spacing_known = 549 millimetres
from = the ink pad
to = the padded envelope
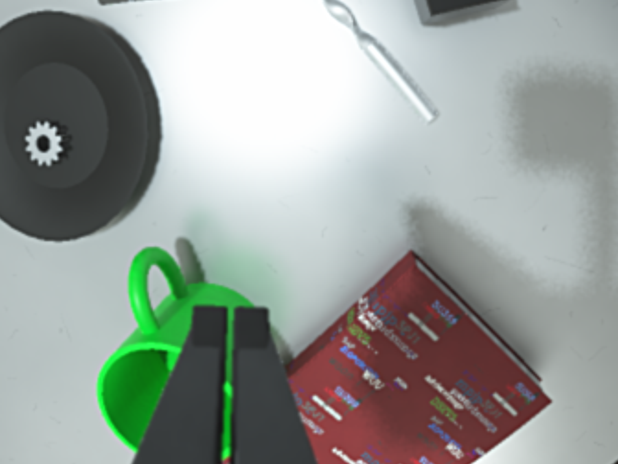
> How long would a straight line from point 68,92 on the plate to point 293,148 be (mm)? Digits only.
138
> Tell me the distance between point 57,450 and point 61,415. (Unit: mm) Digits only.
41
